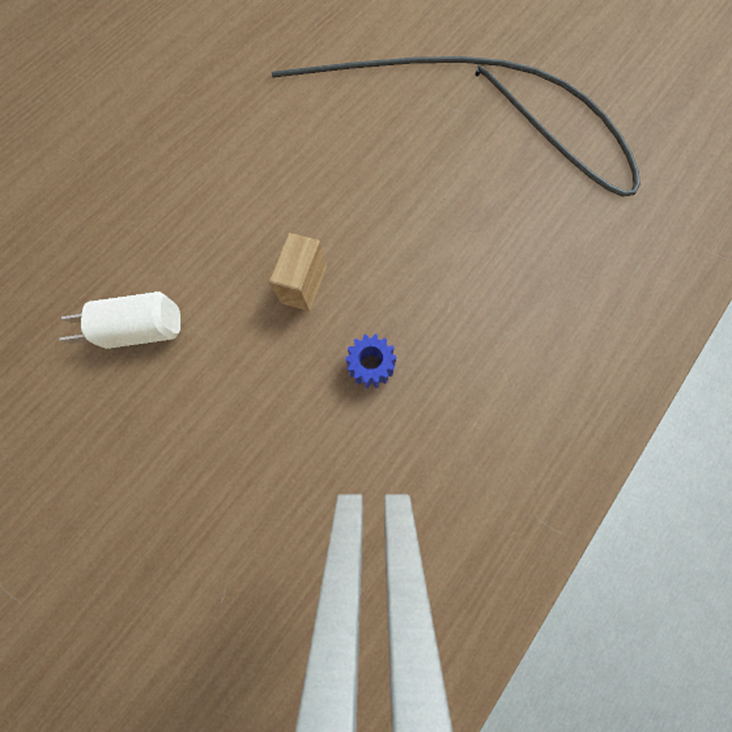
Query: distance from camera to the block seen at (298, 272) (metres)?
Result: 0.182 m
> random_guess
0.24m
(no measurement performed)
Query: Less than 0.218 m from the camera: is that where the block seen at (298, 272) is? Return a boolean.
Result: True
